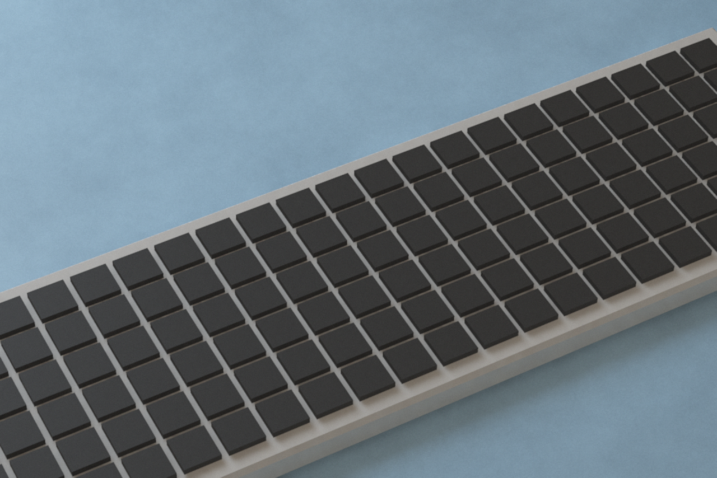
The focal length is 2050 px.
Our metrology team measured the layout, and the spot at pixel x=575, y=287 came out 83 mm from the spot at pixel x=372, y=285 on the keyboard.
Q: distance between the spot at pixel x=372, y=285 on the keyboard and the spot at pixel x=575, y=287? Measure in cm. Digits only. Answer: 8.3
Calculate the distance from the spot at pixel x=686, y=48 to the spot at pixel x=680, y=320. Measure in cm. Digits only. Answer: 15.1
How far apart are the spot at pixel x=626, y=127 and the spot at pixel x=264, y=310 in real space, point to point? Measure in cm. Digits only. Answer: 19
